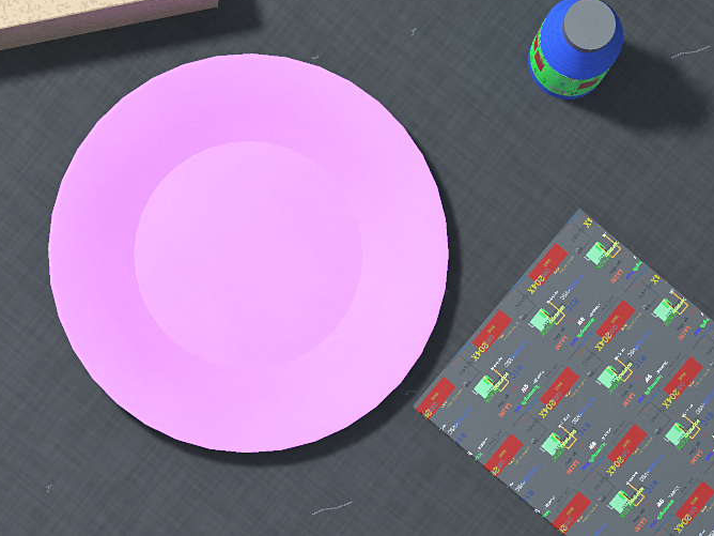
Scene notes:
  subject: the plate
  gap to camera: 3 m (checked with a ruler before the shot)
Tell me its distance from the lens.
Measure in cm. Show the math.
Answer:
Distance from the camera ≈ 300.0 cm (as stated)
So the depth is 300.0 cm.
